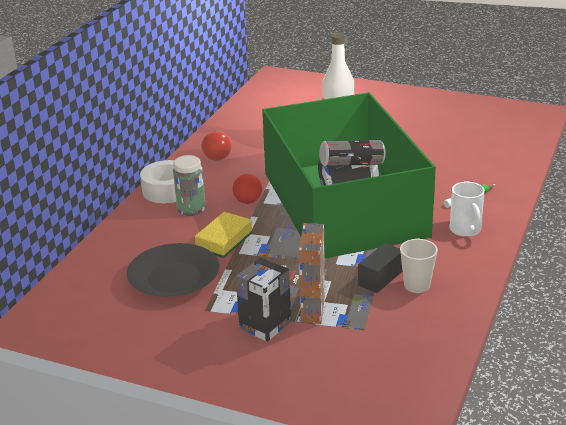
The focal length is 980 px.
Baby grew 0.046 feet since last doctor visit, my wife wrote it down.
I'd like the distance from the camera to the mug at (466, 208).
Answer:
~6.7 feet
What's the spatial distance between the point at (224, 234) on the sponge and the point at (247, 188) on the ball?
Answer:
~0.5 feet
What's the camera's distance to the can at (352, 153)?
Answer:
~6.8 feet
